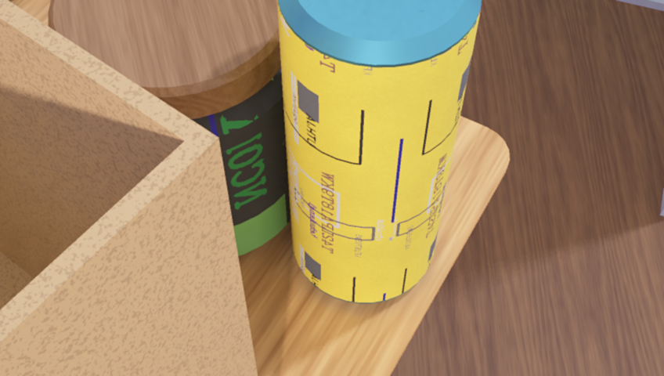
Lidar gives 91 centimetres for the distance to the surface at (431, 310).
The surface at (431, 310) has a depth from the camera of 91 centimetres.
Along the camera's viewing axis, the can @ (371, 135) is 19 centimetres out.
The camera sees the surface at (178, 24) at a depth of 21 centimetres.
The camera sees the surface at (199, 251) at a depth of 14 centimetres.
